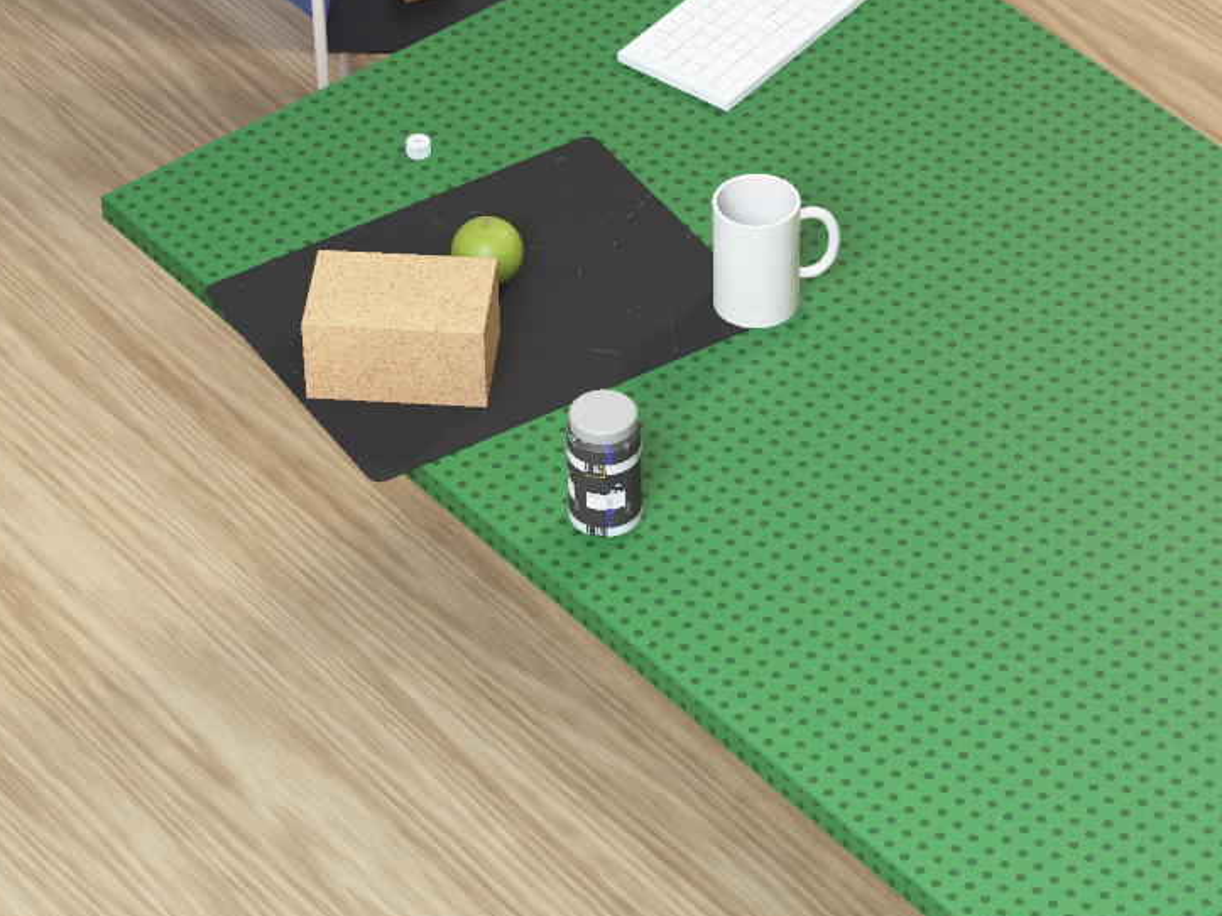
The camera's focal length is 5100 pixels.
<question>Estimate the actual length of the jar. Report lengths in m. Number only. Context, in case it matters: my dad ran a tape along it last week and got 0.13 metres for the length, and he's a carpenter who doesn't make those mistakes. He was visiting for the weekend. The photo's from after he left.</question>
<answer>0.13</answer>
